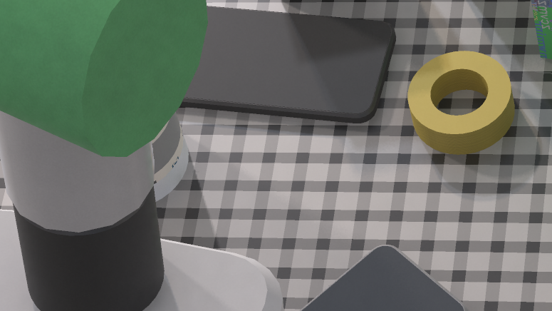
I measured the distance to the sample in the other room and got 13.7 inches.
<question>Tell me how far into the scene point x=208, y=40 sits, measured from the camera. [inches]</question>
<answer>62.2 inches</answer>
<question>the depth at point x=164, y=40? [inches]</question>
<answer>33.6 inches</answer>
